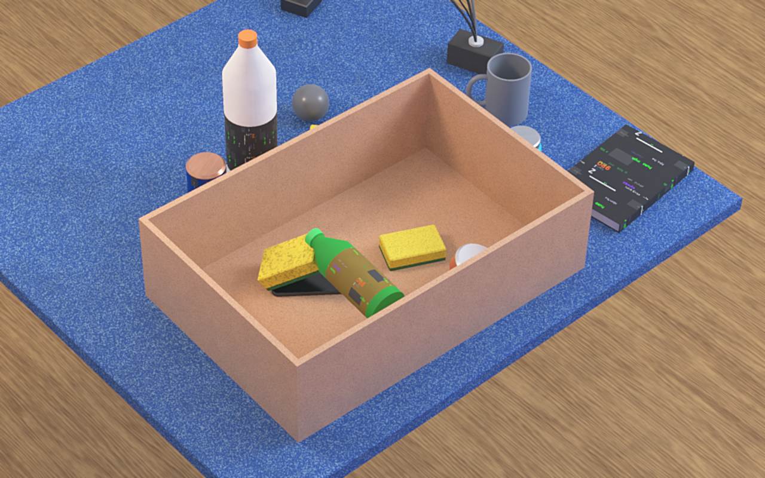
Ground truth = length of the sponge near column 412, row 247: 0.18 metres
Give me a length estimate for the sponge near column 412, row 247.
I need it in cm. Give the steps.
Real size = 18.0 cm (as stated)
No estimate is needed, so the answer is 18.0 cm.
